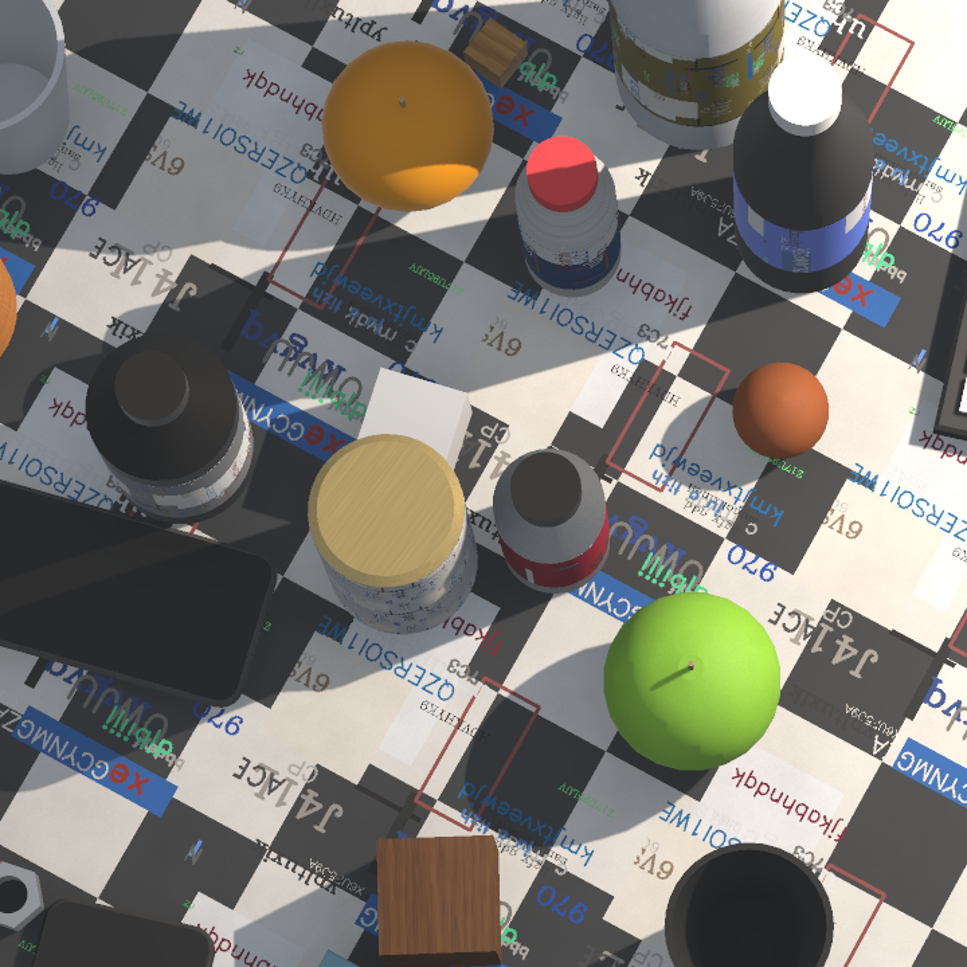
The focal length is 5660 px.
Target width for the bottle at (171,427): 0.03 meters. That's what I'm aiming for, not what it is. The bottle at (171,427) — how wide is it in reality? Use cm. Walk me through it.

Depth ≈ 241.0 cm
Endpoints: (105, 461), (238, 395)
Size in pixels = √((238 − 105)² + (461 − 395)²) = 148 px
Physical size = depth × size in pixels / focal length = 241.0 × 148 / 5660 = 6.3 cm
